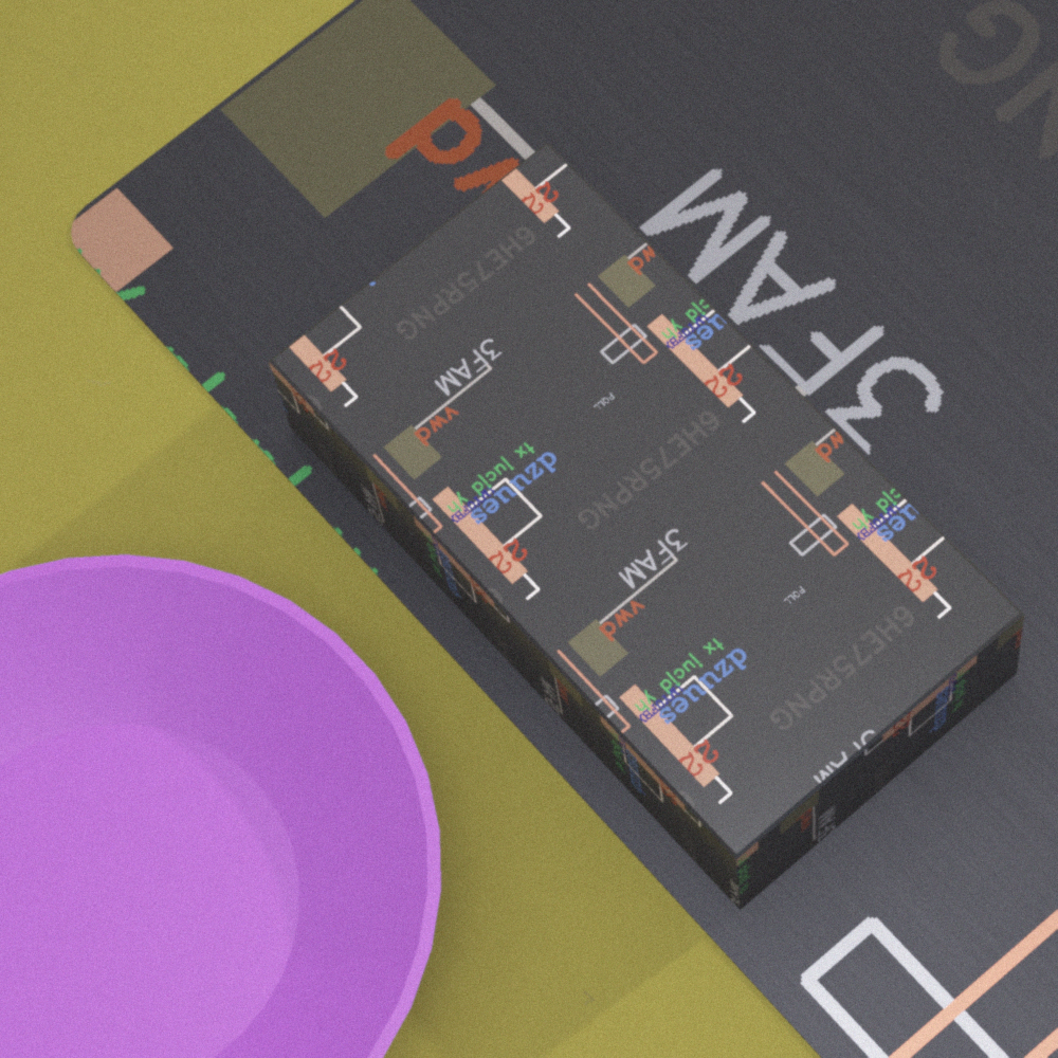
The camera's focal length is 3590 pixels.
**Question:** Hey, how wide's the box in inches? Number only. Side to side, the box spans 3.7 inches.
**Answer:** 3.7

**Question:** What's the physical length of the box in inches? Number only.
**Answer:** 6.7

